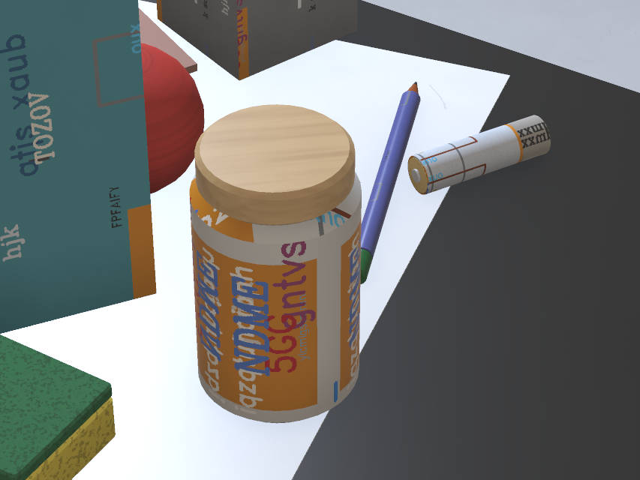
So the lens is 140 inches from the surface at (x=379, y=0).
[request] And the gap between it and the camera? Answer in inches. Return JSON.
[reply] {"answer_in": 140}
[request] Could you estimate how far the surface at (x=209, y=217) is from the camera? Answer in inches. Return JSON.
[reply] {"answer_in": 42}
